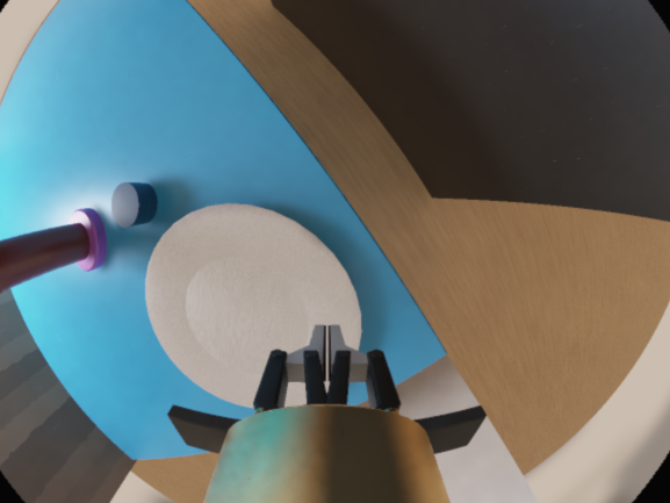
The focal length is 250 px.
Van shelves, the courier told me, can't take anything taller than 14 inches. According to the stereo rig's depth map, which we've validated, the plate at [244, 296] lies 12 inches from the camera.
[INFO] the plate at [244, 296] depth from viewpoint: 12 inches.
